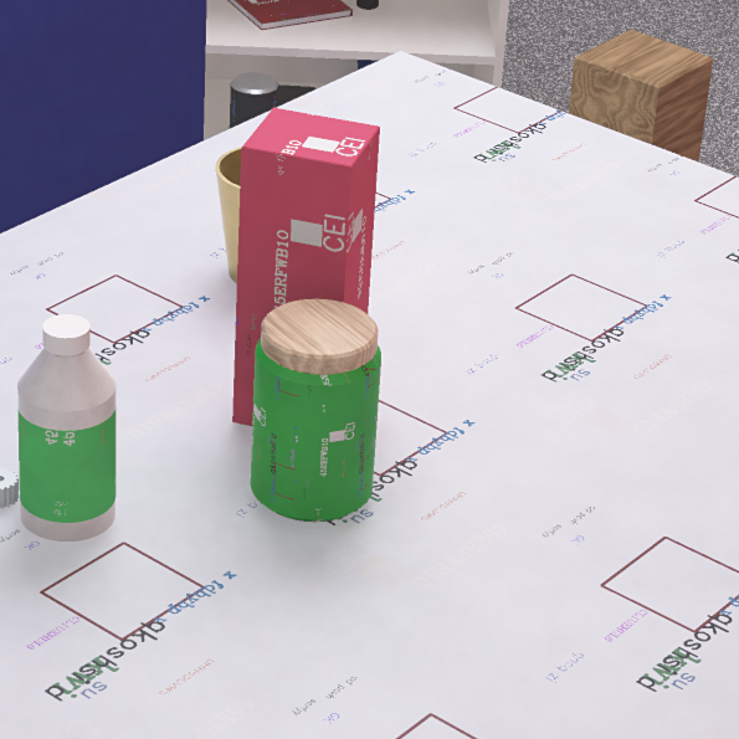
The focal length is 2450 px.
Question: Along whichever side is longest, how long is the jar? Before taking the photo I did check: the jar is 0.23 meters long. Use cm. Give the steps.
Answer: Real size = 23.0 cm, as given
No estimate is needed, so the answer is 23.0 cm.
